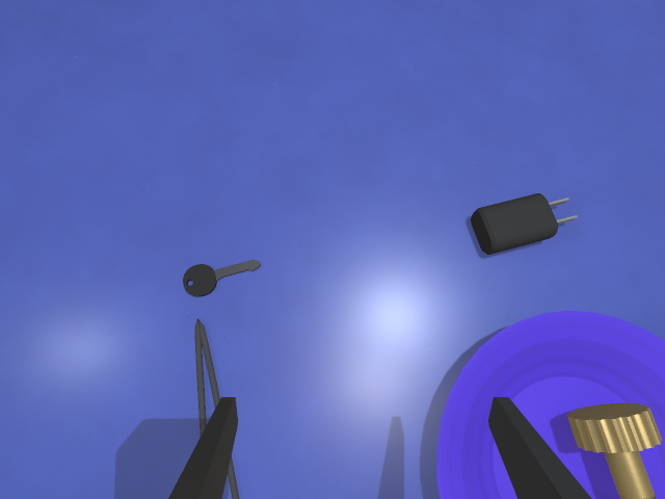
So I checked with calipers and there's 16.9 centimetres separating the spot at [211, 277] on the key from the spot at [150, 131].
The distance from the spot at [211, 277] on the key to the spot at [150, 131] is 16.9 centimetres.
